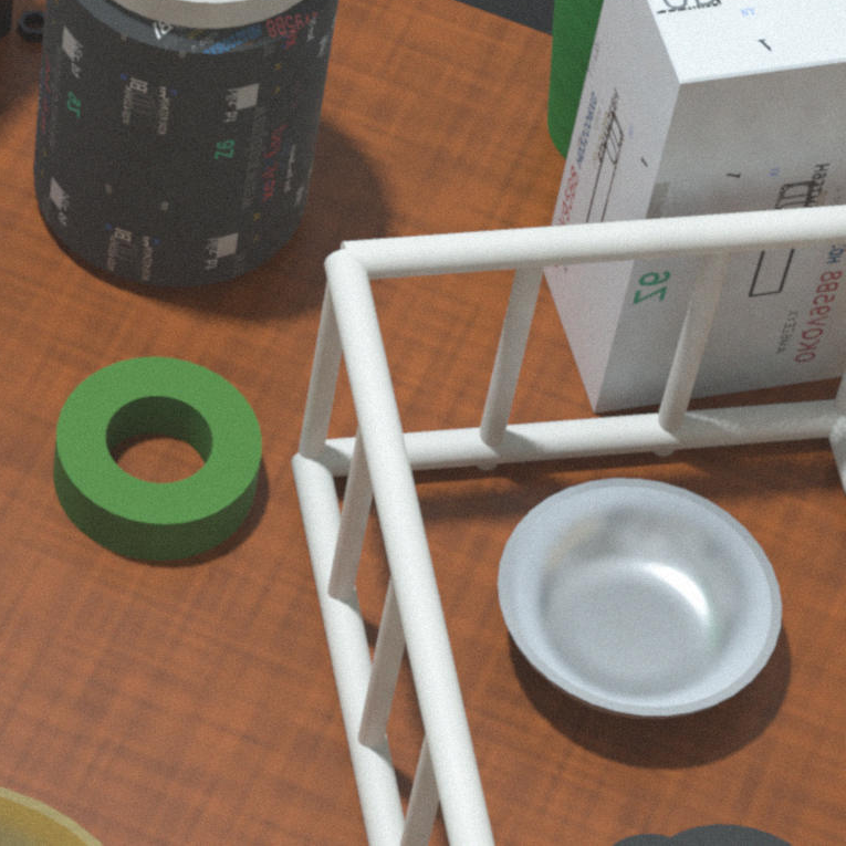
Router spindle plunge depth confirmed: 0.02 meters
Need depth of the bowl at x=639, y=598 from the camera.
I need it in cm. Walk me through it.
Physical span: about 8.2 cm
Opposite edges: (500, 598), (780, 598)
Span in pixels = 780 - 500 = 280 px
Focal length: about 4260 px
Distance = focal length * physical span / span in pixels = 4260 * 8.2 / 280 = 124.8 cm
